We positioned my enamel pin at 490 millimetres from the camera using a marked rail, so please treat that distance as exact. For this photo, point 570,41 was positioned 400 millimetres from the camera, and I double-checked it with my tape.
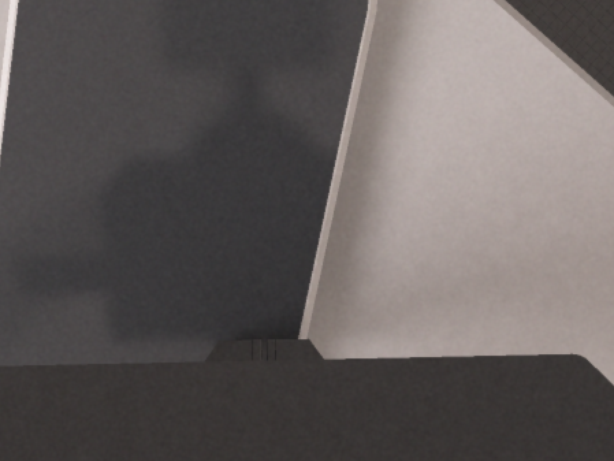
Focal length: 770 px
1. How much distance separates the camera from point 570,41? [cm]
40 cm
